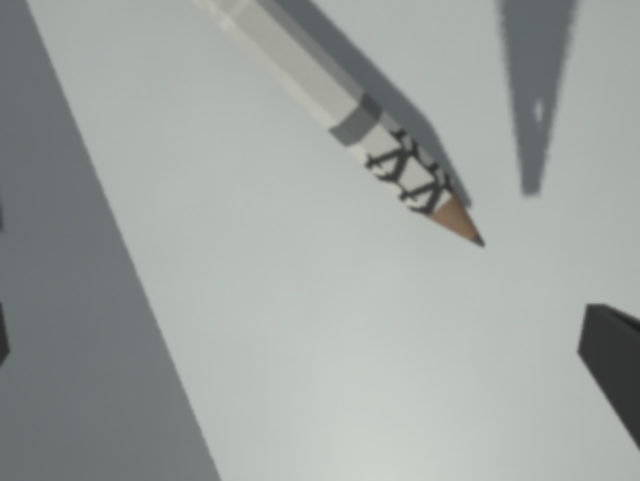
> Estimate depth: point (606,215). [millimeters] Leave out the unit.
106
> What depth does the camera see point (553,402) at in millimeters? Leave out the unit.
124
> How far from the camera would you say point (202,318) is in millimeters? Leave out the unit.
108
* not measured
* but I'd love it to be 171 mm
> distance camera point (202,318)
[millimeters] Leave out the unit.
108
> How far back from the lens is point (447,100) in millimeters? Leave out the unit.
93
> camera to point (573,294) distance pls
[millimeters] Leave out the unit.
113
